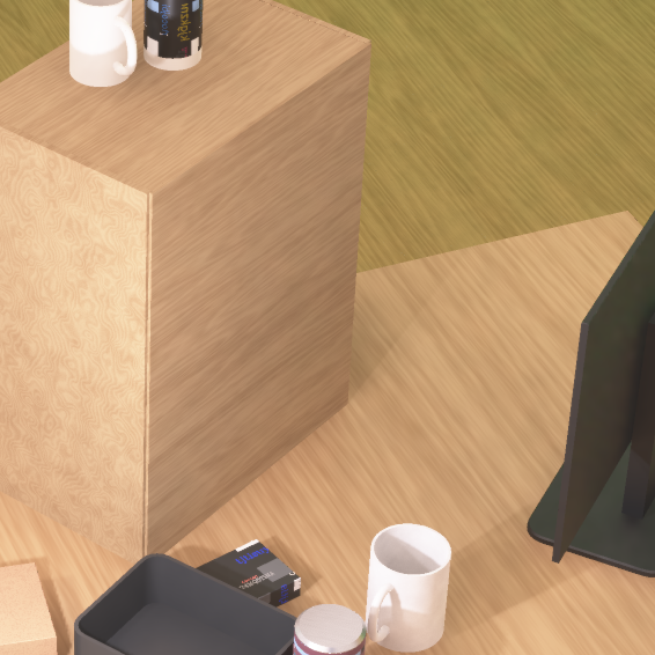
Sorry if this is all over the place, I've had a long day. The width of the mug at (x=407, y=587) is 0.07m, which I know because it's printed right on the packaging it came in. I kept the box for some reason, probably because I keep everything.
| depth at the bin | 2.55m. |
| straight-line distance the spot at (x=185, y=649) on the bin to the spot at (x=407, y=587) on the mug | 0.21m. |
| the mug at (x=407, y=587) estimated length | 0.11m. |
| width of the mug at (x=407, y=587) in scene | 0.07m. |
